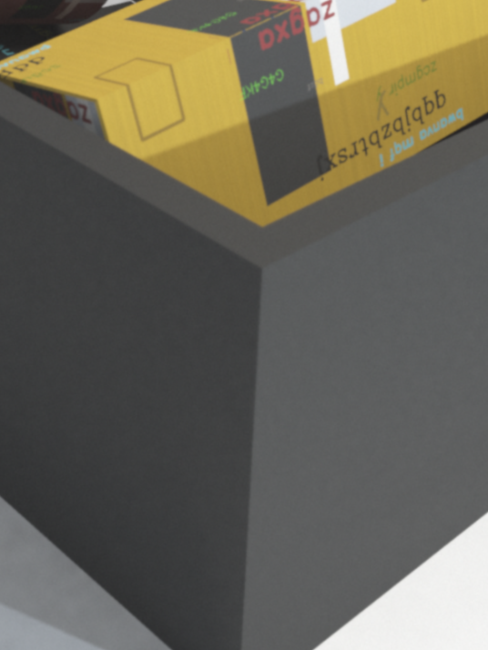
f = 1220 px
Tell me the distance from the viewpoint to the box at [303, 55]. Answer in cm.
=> 40.7 centimetres
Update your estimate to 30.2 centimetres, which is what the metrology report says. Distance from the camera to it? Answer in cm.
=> 30.2 centimetres
